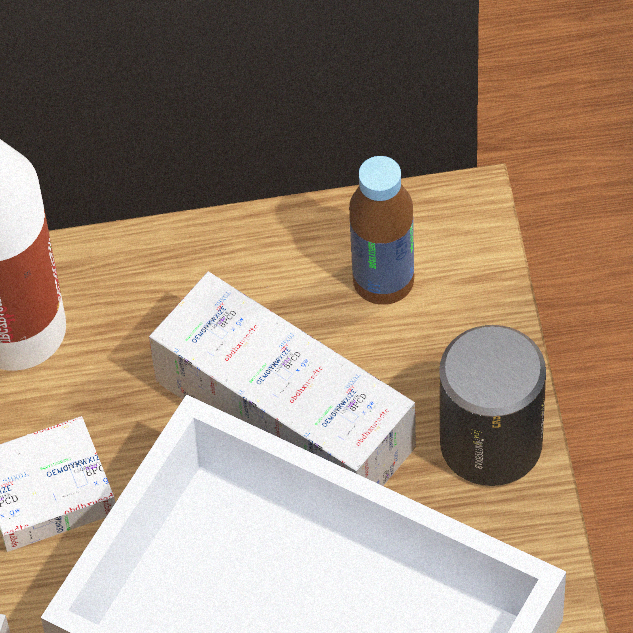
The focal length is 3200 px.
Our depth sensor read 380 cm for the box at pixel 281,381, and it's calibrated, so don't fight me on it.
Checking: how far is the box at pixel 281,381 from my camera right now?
No need to estimate: it's 380 cm.

